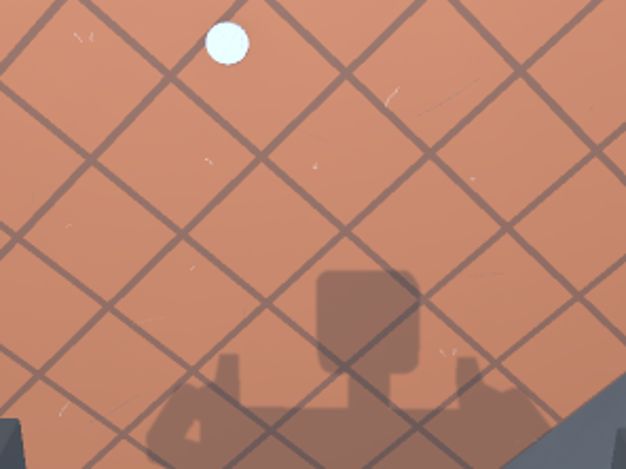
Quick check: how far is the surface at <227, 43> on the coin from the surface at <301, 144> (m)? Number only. 0.058
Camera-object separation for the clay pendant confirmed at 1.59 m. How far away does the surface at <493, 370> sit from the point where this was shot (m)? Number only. 0.476
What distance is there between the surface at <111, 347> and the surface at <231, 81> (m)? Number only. 0.153
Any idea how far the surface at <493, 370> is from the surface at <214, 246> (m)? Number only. 0.159
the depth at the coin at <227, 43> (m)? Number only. 0.394
